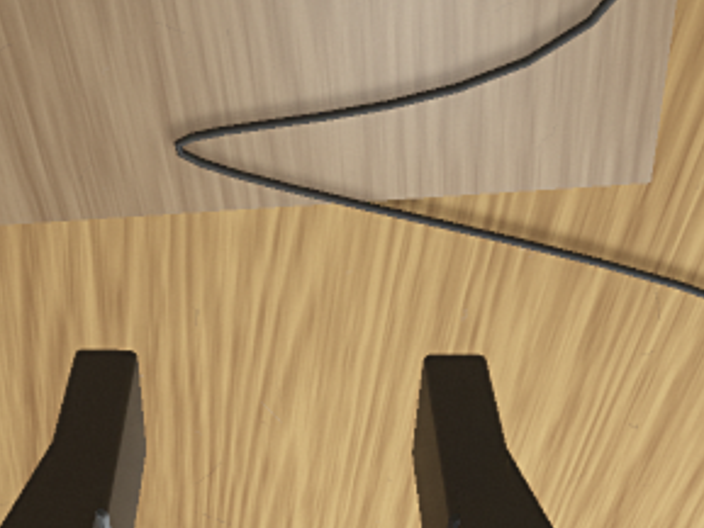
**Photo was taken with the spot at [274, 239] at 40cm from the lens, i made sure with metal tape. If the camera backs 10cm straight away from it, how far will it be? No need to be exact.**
50cm.

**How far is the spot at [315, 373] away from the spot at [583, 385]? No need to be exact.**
12cm.

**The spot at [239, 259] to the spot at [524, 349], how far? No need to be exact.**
13cm.

